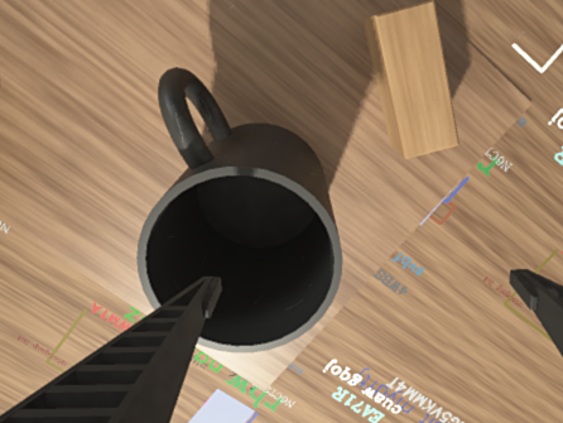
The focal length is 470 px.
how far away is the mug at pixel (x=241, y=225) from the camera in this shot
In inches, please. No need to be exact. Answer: I'd estimate 10 in.
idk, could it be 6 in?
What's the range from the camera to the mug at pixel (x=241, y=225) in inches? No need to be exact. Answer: Roughly 10 in.
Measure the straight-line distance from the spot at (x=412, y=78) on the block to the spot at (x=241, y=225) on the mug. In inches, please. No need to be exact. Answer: 5 in or so.
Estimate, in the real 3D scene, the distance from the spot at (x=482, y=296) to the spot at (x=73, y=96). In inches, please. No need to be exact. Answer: I get 10 in.
